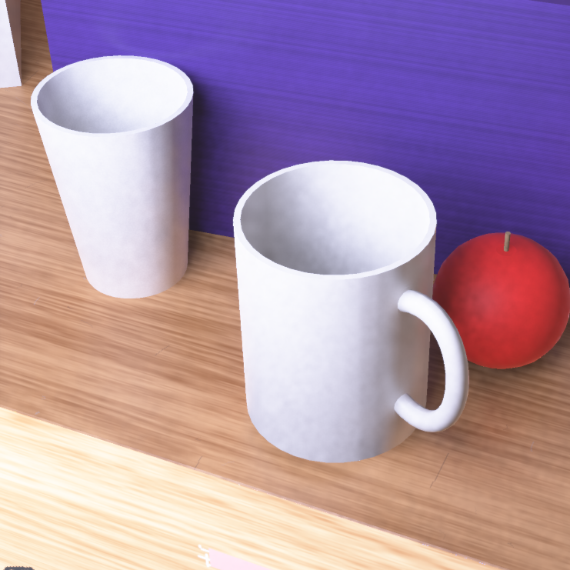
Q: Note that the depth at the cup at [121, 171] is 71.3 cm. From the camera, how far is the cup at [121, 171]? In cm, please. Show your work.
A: Depth = 71.3 cm (from the question)
Answer: 71.3 cm
